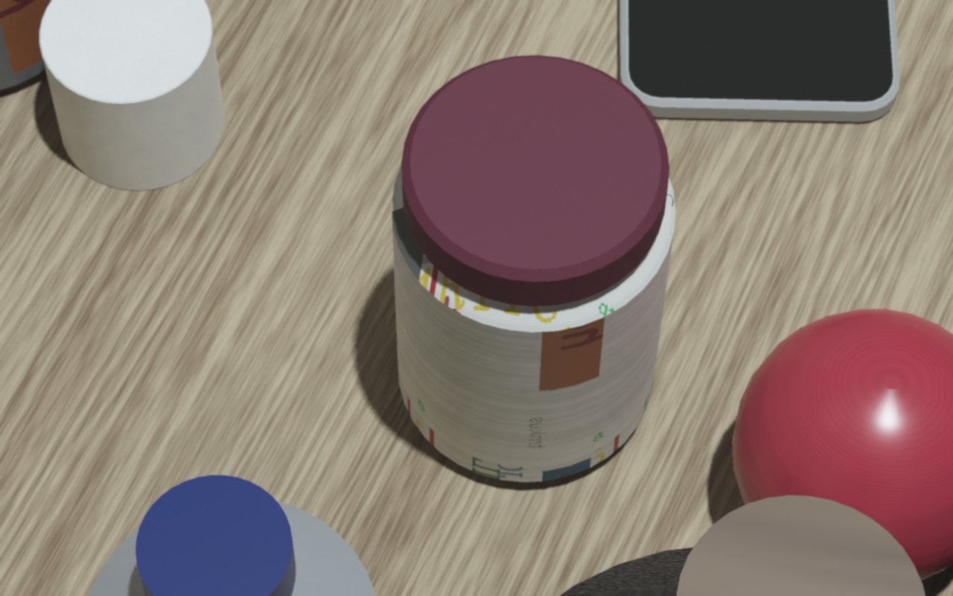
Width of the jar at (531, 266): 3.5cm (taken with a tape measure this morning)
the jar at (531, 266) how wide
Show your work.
Physical span = 3.5 cm (as stated)
There's nothing to calculate: the width is 3.5 cm.
